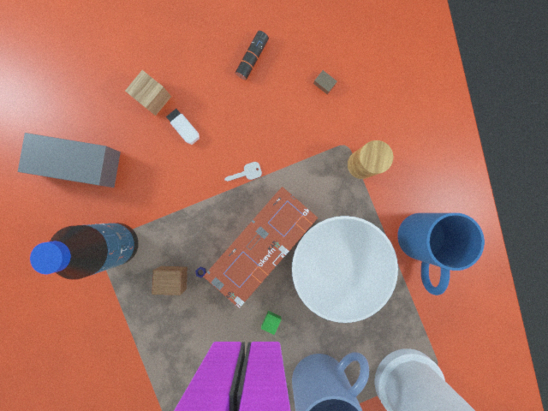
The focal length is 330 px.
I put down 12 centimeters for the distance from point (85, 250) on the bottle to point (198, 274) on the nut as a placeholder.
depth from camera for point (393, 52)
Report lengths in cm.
~46.7 centimeters
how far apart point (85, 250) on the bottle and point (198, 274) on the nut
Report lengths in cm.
~15.1 centimeters
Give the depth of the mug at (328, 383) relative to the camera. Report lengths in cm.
~37.7 centimeters
